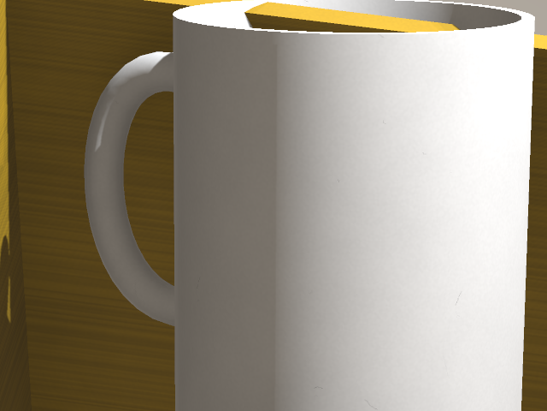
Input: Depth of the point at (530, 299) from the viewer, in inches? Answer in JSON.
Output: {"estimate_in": 19.7}
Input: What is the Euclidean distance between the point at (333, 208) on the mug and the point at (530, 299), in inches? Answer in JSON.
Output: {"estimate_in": 5.1}
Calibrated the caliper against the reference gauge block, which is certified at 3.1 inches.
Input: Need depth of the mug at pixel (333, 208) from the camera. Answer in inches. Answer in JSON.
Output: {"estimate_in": 15.3}
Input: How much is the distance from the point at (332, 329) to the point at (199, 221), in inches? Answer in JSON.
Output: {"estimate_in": 1.6}
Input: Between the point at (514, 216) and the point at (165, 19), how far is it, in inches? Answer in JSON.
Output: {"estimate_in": 4.1}
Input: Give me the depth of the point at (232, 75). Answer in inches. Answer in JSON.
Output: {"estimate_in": 15.5}
